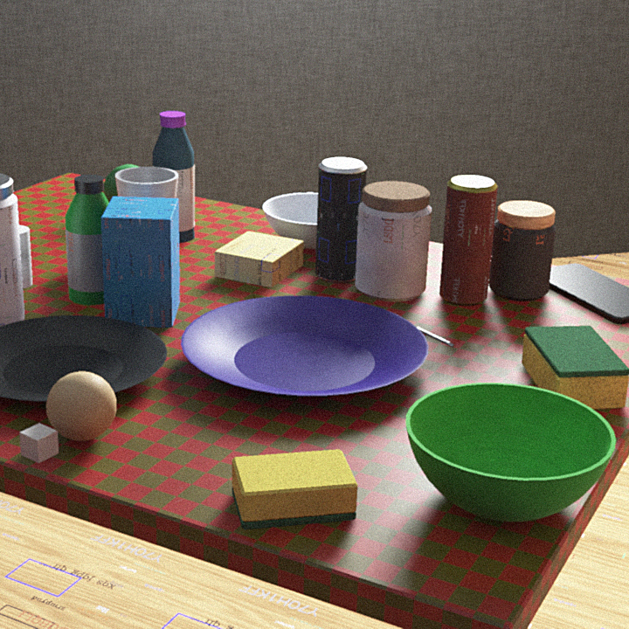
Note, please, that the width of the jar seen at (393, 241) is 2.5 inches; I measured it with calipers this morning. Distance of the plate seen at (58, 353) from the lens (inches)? 37
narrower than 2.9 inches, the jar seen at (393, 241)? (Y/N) Y.
